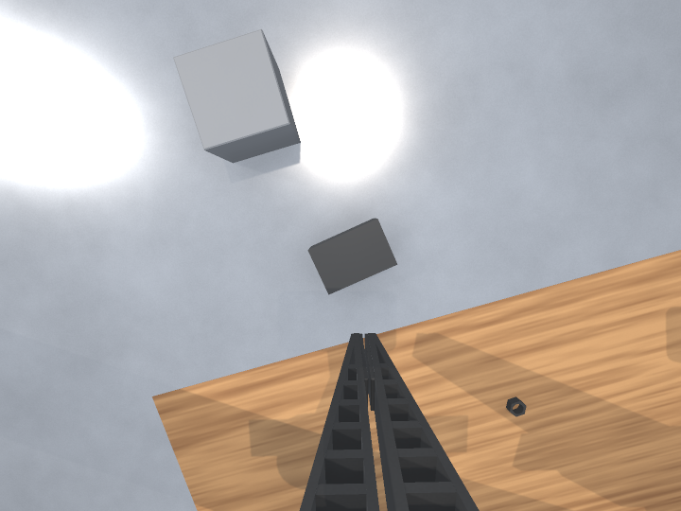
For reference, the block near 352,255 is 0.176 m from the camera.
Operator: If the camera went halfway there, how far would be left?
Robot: 0.088 m.
